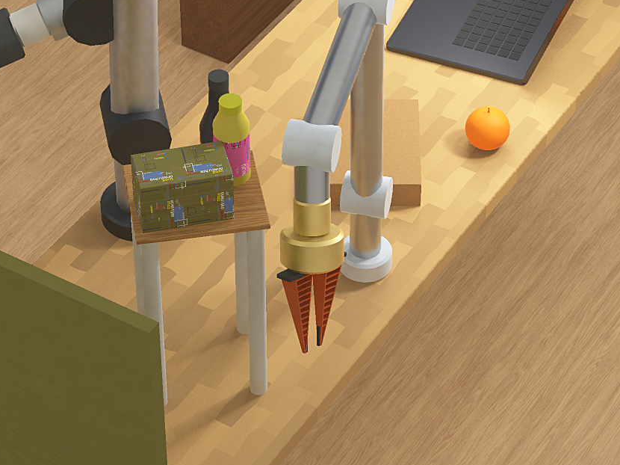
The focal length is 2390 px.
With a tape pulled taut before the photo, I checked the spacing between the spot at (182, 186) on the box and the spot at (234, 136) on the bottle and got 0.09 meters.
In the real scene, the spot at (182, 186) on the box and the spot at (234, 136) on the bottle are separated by 0.09 meters, point to point.
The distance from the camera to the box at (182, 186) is 2.65 meters.
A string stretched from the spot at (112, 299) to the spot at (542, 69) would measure 0.74 meters.
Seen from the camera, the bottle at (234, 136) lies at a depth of 2.69 meters.
